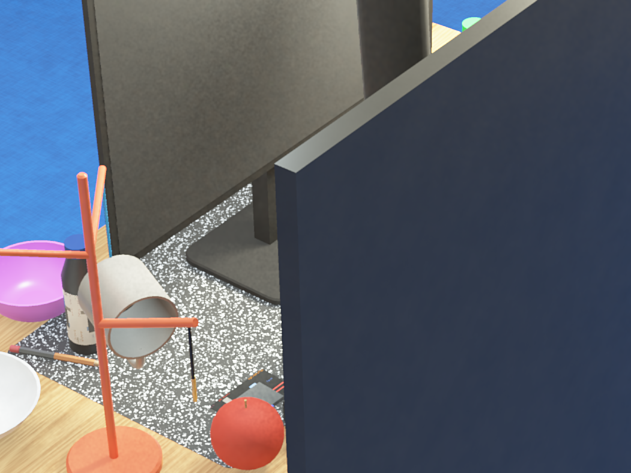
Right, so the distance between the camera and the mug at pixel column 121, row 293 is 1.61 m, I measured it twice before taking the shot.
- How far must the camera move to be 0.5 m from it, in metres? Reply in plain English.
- That comes to 1.11 m.
